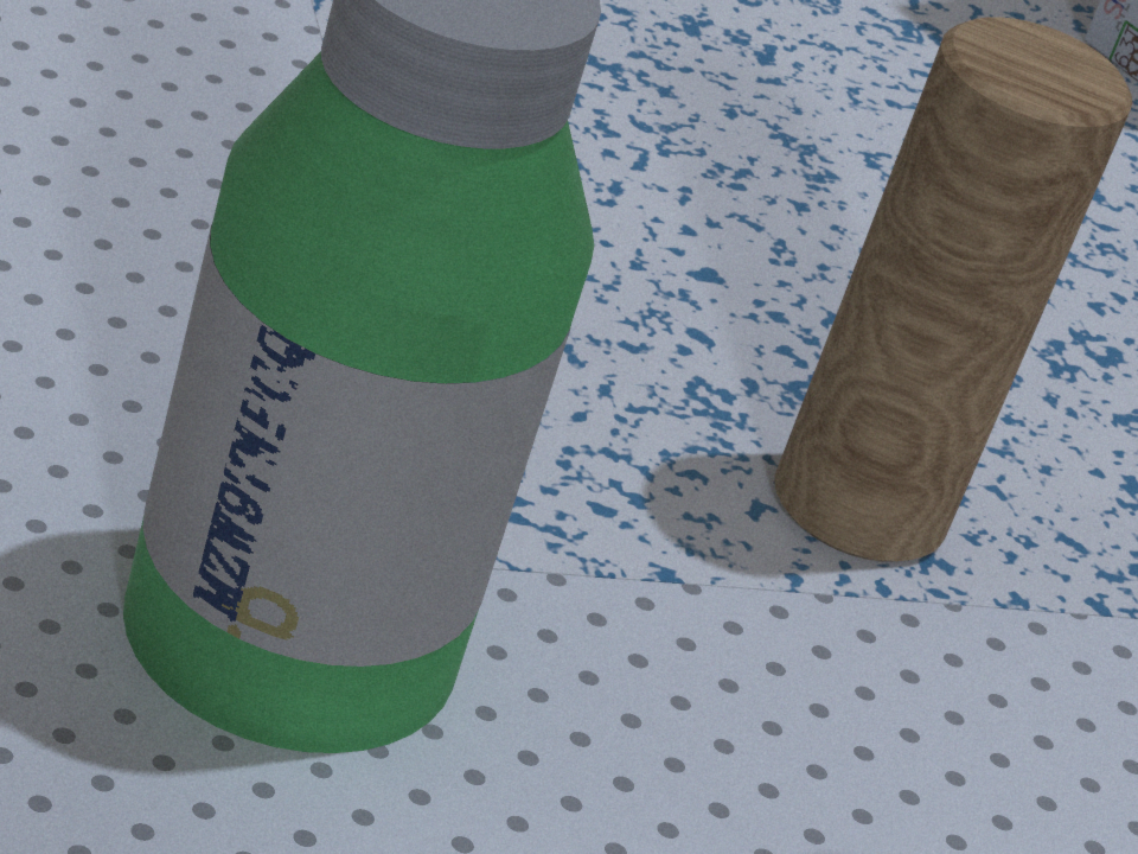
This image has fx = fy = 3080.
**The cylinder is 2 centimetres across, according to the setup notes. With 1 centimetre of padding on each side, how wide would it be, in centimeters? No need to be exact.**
4 centimetres

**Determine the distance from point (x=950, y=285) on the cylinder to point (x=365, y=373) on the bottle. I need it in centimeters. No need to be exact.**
~8 centimetres

